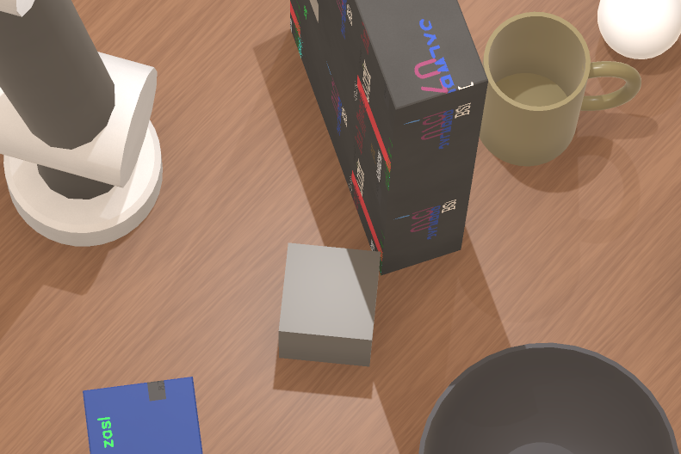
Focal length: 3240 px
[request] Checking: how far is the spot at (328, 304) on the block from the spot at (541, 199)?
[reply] 0.18 m.
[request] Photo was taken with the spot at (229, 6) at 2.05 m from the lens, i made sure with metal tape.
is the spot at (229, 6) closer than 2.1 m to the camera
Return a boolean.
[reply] True
